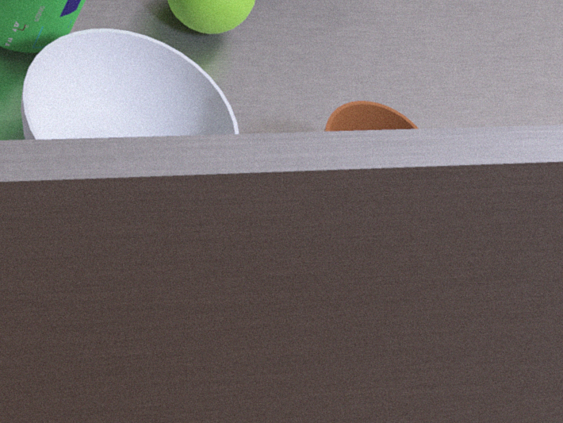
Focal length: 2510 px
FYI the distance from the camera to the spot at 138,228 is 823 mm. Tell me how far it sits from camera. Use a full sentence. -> The distance from the camera to the spot at 138,228 is 823 mm.
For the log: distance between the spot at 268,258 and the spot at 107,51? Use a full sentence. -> As the crow flies, the spot at 268,258 to the spot at 107,51 is 579 mm.
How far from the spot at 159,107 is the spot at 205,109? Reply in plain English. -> Straight-line distance, the spot at 205,109 to the spot at 159,107: 29 mm.
